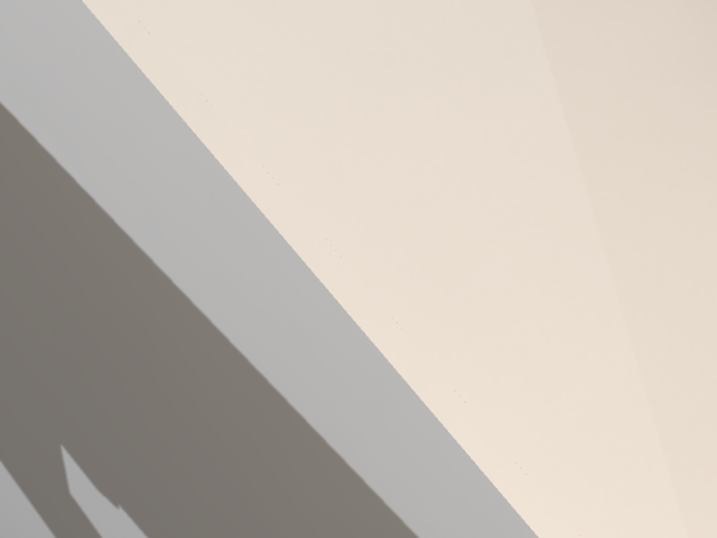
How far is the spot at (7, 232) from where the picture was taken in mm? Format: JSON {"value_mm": 535}
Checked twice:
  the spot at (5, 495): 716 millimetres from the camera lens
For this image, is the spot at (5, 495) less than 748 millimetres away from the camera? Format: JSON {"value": true}
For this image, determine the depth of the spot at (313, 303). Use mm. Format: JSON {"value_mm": 356}
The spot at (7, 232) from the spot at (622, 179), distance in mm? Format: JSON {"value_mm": 173}
